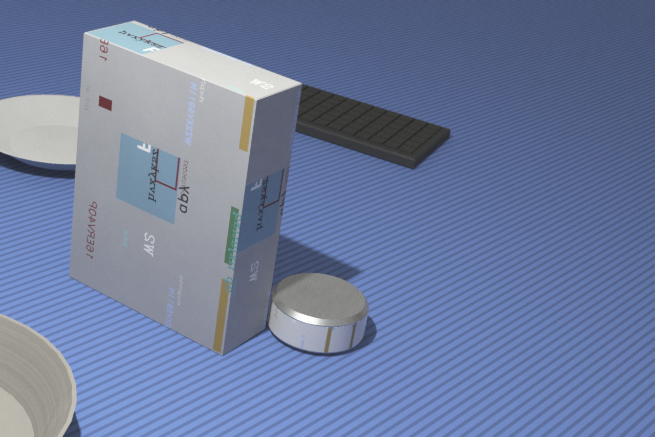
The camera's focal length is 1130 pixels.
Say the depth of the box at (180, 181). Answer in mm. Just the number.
898

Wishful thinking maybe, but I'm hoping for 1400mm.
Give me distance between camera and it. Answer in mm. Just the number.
898

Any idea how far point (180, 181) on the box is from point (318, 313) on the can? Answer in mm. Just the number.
161

